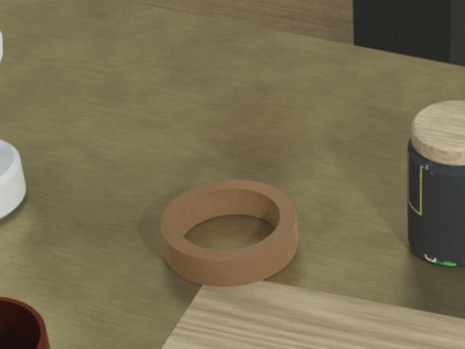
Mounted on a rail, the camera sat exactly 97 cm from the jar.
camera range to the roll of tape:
99.6 cm
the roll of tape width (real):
10.1 cm
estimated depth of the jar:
97 cm
